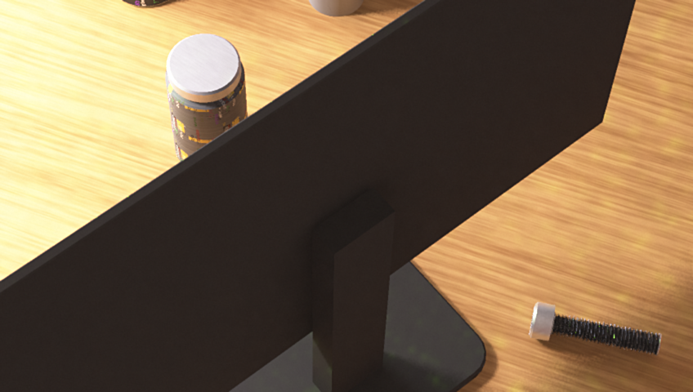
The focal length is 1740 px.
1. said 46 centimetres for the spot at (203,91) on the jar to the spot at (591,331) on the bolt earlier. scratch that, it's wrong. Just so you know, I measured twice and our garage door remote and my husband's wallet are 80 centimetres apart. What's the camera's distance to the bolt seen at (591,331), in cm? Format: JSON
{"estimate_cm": 146.4}
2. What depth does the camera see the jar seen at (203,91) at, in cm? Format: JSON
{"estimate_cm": 143.8}
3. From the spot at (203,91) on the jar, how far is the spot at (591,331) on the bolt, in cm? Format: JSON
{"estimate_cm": 38.3}
